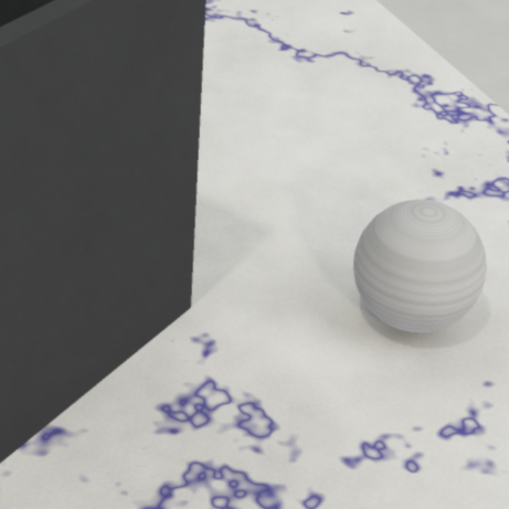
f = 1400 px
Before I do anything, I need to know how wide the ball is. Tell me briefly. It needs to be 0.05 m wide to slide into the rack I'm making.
The width of the ball is 0.04 m.
